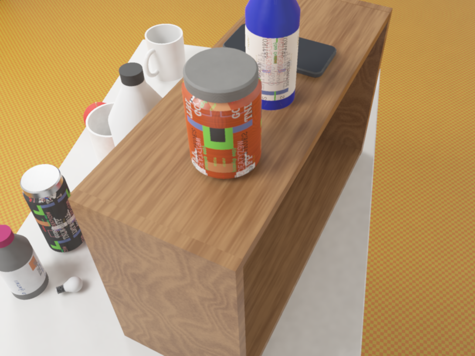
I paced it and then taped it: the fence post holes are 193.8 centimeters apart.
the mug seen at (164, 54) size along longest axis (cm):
12.5
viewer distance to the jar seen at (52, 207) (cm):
74.3
